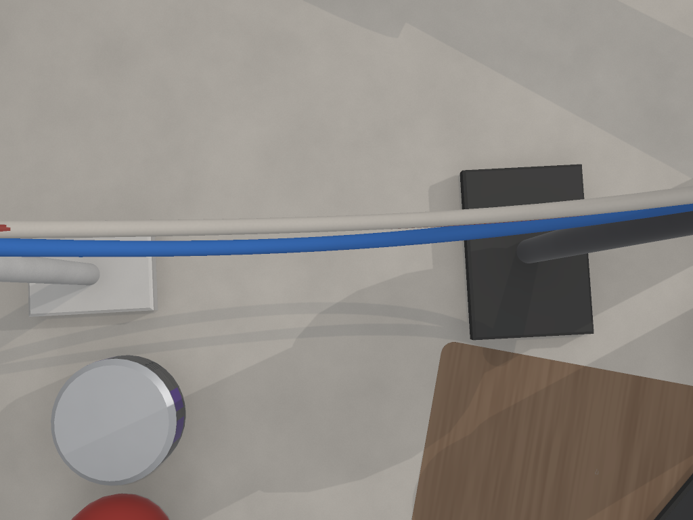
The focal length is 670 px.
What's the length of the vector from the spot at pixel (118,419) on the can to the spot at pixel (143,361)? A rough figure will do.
0.04 m
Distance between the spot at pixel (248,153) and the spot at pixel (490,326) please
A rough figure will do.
0.22 m
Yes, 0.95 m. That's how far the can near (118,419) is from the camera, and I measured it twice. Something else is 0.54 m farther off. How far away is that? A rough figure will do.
1.49 m
